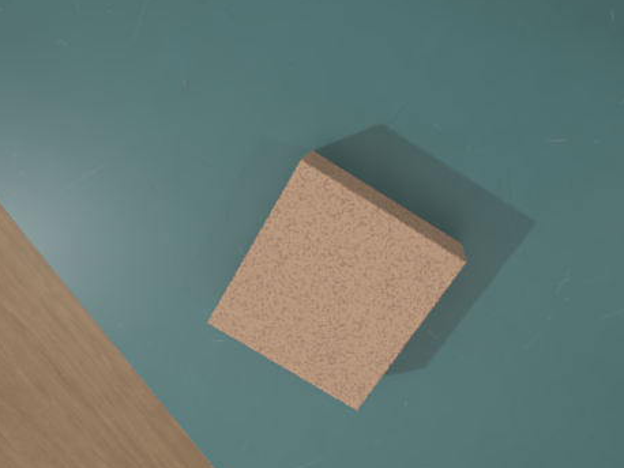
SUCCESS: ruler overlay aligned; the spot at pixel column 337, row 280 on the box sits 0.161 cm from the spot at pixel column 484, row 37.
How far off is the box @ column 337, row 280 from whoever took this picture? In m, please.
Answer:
0.33 metres.
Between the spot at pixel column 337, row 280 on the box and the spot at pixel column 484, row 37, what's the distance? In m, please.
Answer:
It looks closer to 0.161 metres, so I'd double-check that 0.161 cm.
